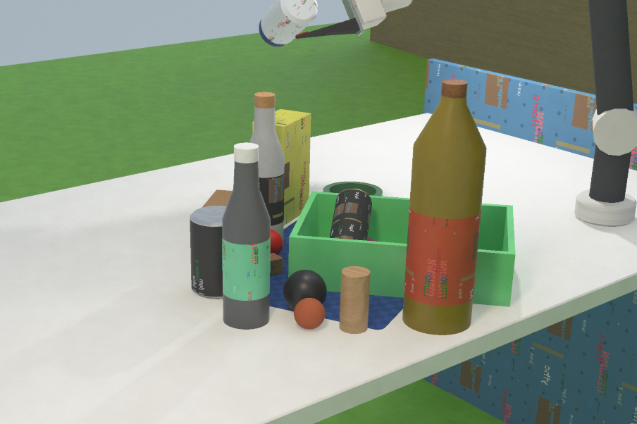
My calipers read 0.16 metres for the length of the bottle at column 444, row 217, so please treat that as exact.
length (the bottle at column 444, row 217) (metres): 0.16
